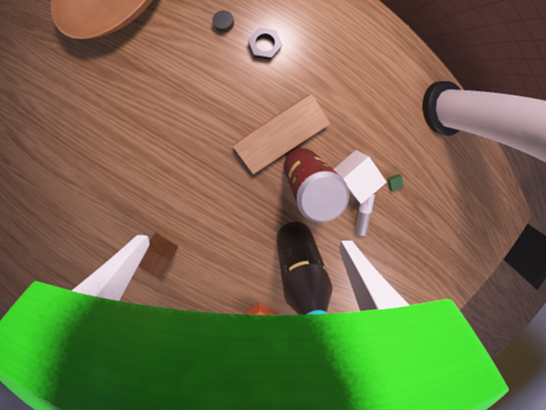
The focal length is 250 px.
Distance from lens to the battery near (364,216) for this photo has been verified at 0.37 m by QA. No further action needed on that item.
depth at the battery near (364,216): 0.37 m.
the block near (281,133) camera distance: 0.312 m.
